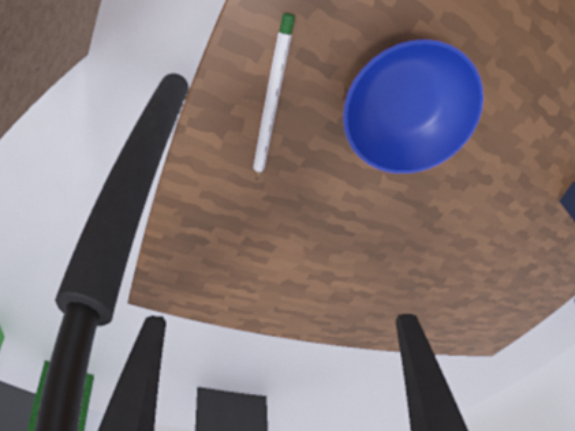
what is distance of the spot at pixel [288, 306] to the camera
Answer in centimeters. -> 48.4 cm
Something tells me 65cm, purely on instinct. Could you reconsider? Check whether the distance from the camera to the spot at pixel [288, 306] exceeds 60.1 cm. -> no
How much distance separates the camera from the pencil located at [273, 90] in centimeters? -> 26.2 cm
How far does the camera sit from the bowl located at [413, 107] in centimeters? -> 28.2 cm
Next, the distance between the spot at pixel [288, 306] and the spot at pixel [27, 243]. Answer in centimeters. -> 154.5 cm
